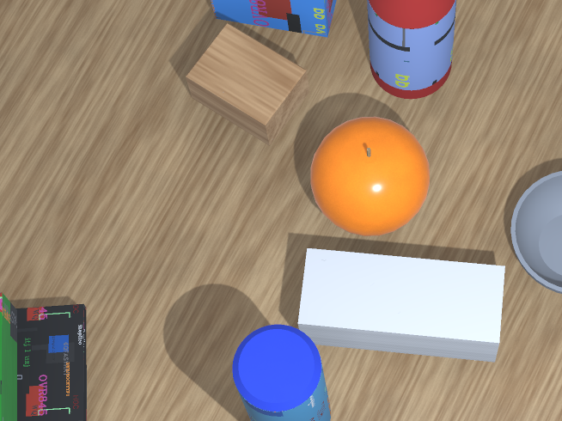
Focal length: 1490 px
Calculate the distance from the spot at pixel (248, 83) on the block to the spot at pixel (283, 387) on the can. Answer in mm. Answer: 263 millimetres.
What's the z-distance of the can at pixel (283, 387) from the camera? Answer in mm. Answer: 871 millimetres.
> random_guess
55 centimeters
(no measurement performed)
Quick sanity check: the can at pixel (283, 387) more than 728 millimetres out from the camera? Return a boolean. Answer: True
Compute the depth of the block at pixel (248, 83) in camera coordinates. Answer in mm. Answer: 1047 millimetres.
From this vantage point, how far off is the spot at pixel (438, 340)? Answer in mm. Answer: 970 millimetres.
